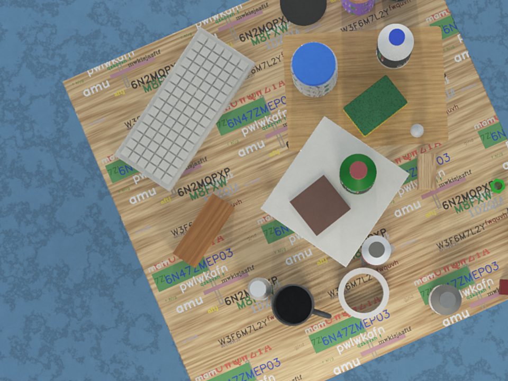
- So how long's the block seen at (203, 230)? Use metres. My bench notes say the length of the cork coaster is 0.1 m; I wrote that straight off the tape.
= 0.14
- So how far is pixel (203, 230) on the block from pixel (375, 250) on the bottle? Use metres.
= 0.34
